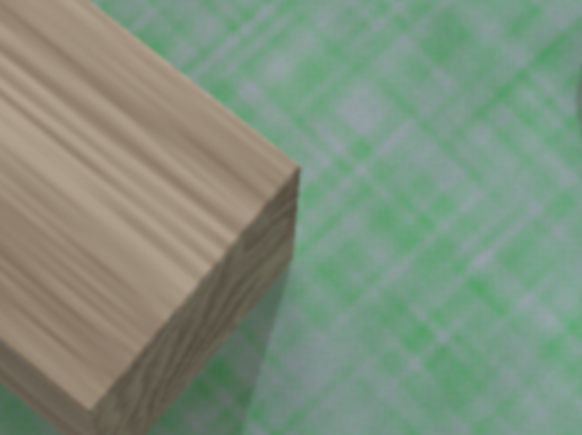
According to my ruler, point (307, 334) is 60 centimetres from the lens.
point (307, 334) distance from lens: 60 centimetres
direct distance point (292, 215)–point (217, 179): 4.1 centimetres
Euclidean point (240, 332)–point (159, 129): 9.5 centimetres
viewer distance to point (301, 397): 59.6 centimetres
